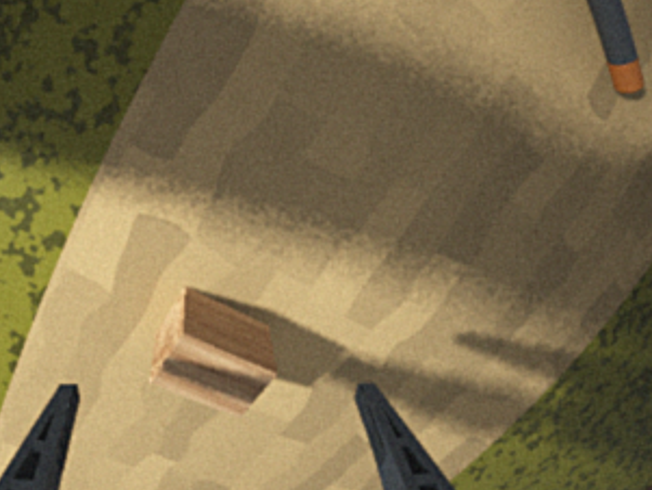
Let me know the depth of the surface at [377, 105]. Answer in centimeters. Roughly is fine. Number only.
17
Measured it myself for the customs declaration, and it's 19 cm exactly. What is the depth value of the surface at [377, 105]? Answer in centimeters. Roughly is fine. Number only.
19
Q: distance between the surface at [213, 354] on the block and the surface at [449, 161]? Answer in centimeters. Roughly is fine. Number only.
13
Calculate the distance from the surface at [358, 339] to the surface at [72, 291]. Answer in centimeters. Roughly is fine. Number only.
14
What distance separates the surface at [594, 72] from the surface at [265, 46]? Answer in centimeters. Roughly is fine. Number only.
16
